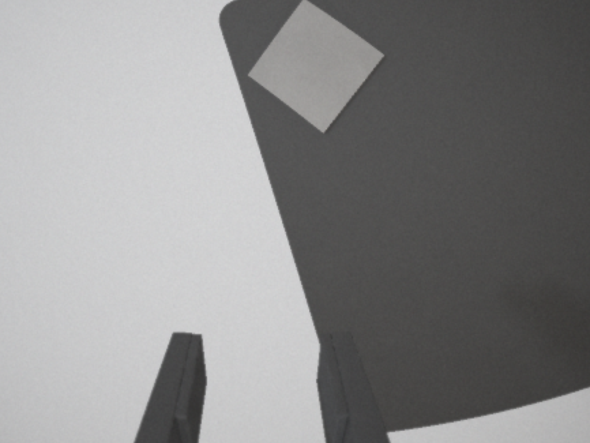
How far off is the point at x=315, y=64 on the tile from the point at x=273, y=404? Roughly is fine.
12 in

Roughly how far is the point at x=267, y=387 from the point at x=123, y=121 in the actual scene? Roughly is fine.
11 in

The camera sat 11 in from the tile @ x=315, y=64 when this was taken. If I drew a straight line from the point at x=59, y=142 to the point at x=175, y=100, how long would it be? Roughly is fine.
5 in

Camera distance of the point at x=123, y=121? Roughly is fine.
13 in

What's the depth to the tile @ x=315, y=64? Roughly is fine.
11 in

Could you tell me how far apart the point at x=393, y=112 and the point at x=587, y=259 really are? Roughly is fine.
8 in

